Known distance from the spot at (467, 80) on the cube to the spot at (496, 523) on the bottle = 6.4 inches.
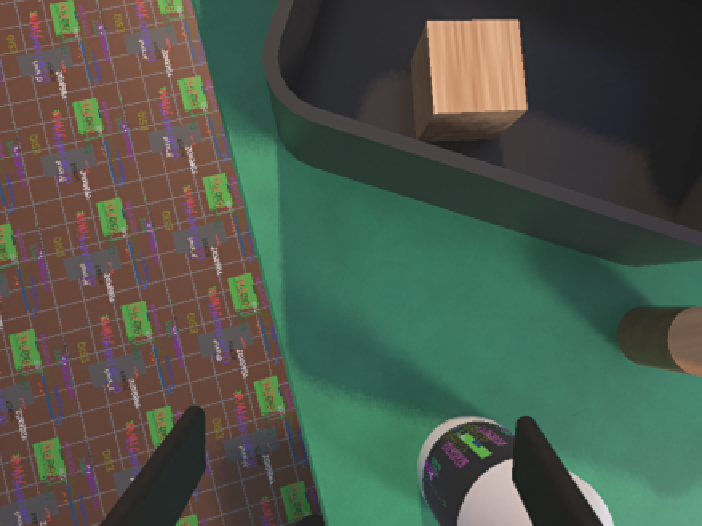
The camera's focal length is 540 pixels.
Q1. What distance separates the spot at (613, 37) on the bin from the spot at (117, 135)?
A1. 28 inches

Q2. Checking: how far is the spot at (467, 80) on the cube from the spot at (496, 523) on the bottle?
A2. 6.4 inches

